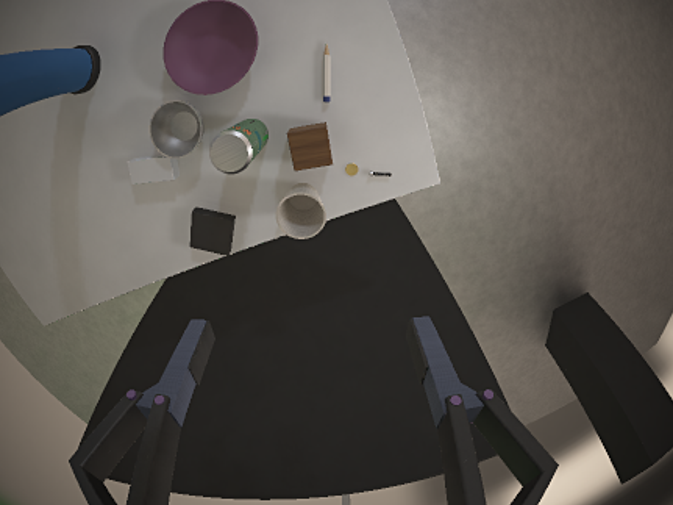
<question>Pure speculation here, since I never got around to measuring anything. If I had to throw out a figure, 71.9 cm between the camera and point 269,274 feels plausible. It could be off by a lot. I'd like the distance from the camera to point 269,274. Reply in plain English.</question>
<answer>About 109.9 cm.</answer>
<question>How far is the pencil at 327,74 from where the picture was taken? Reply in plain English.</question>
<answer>Close to 38.4 cm.</answer>
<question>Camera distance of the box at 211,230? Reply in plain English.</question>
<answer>The box at 211,230 sits about 48.8 cm away.</answer>
